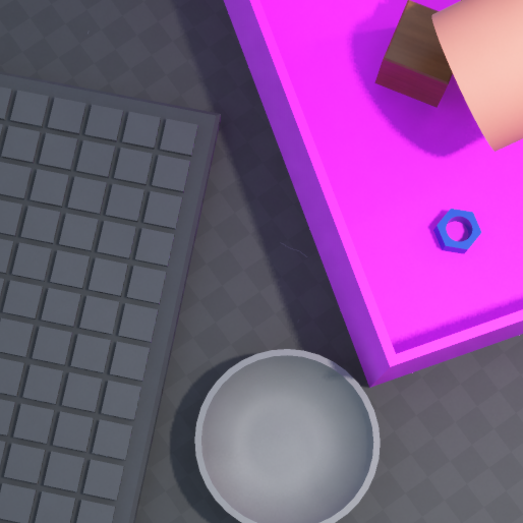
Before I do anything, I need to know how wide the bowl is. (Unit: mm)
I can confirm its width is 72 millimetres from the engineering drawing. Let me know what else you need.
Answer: 72 millimetres
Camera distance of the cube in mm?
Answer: approx. 499 millimetres
